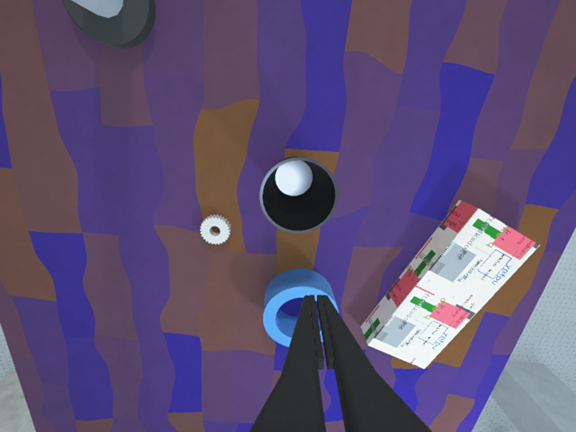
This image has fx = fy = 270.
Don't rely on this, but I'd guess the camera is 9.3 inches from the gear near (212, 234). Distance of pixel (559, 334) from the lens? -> Its depth is about 56.5 inches.
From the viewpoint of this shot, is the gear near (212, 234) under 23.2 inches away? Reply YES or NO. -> YES.
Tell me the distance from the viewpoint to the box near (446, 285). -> Somewhere near 15.2 inches.
